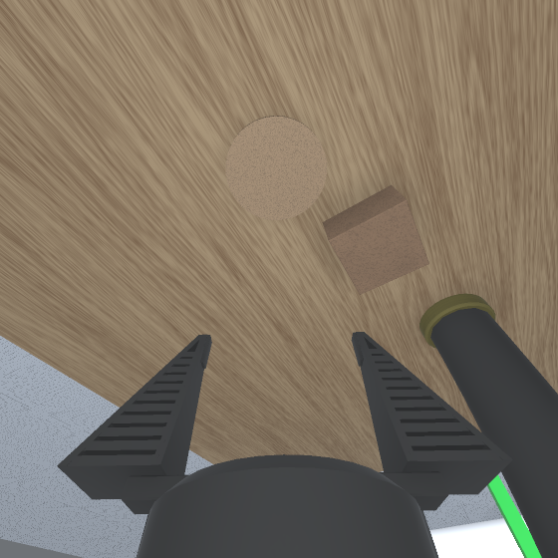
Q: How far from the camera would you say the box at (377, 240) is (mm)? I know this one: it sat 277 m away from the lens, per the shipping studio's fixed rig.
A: 277 m can't be right. It looks like about 277 mm.
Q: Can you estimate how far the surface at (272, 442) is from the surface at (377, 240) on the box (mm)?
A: 511 mm
